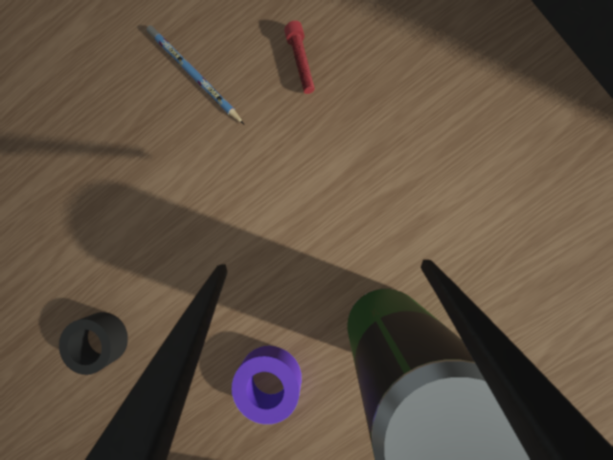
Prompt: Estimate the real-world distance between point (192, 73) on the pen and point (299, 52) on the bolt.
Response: 95 millimetres

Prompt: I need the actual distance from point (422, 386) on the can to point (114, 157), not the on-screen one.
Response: 292 millimetres

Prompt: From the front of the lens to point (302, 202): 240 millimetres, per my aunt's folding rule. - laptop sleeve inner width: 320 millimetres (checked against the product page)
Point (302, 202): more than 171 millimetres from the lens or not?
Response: Yes

